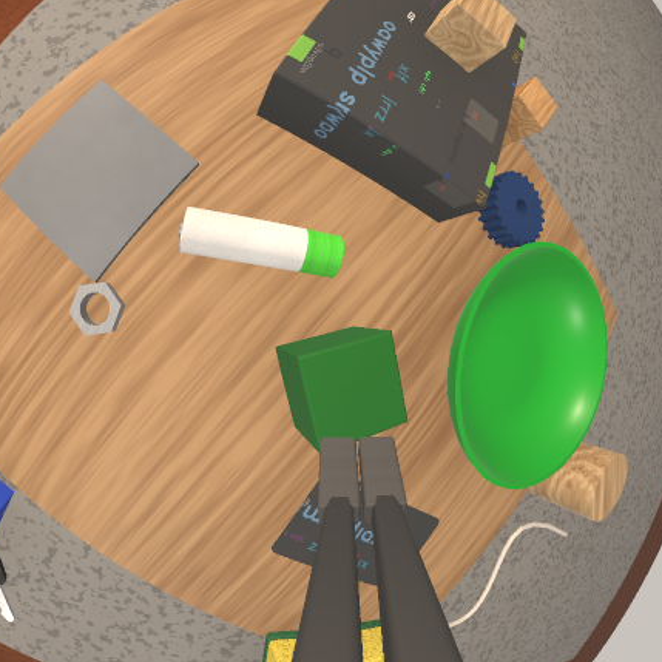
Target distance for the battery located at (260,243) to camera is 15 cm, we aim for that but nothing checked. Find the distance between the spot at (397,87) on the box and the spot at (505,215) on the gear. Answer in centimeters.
9 cm

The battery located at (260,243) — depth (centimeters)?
14 cm

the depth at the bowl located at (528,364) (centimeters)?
22 cm

